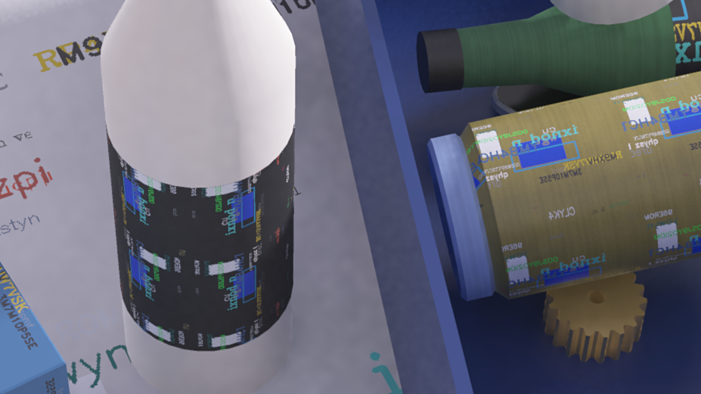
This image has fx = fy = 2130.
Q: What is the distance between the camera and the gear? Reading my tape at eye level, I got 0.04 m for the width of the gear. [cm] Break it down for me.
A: Real span ≈ 4.0 cm (as stated)
Opposite edges: (546, 333), (644, 311)
Span in pixels = √((644 - 546)² + (333 - 311)²) = 100 px
Distance from the camera = focal length × real span / span in pixels = 2130 × 4.0 / 100 = 85.2 cm
